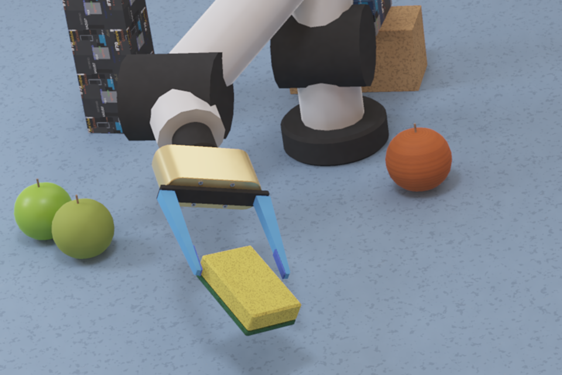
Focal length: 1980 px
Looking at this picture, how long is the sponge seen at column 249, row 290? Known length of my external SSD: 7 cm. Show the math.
Distance: about 188.5 cm
Edges: (217, 252), (279, 327)
Size in the image = sqrt((279 - 217)^2 + (327 - 252)^2) = 97 px
Real size = distance * size in the image / focal length = 188.5 * 97 / 1980 = 9.2 cm
